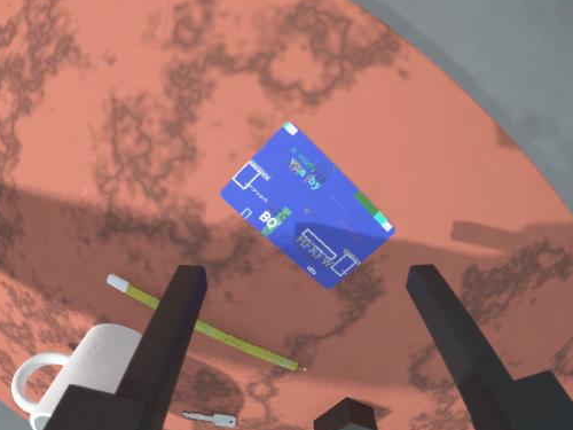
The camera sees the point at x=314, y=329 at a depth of 8.2 in.
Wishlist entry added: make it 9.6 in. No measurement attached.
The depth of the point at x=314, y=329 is 8.2 in.
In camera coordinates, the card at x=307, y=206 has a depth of 7 in.
